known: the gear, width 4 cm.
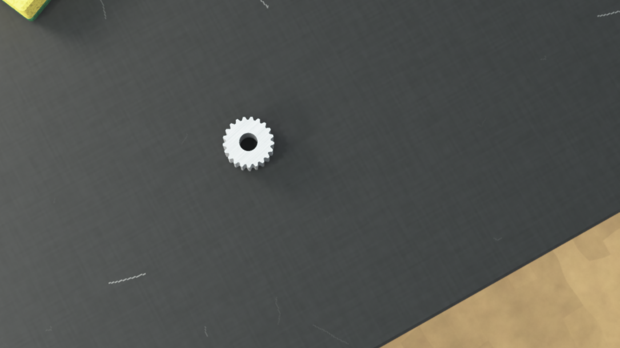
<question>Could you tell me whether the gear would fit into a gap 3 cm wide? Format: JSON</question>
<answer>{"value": false}</answer>
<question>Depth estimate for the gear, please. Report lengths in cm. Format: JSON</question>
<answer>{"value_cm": 85}</answer>
